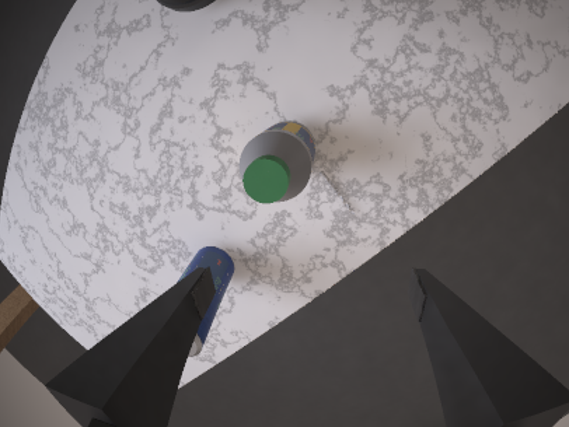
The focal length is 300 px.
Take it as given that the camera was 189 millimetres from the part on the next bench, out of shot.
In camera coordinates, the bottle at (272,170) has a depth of 186 millimetres.
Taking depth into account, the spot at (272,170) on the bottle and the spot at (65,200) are 369 millimetres apart.
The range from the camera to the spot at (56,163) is 341 millimetres.
